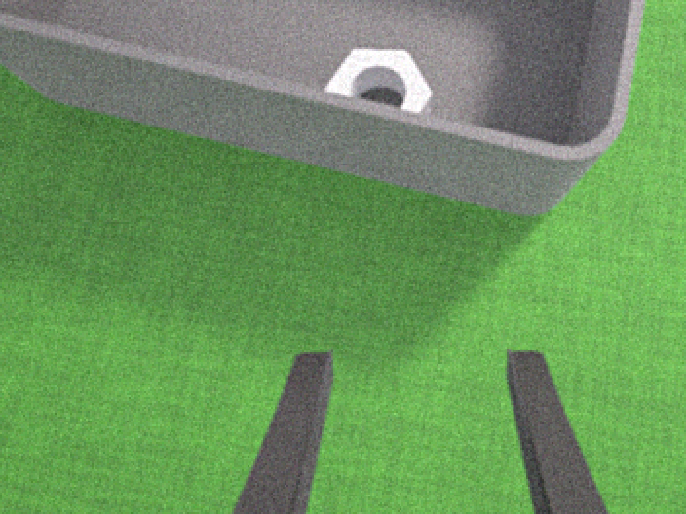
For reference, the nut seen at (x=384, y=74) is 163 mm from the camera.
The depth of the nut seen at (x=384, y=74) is 163 mm.
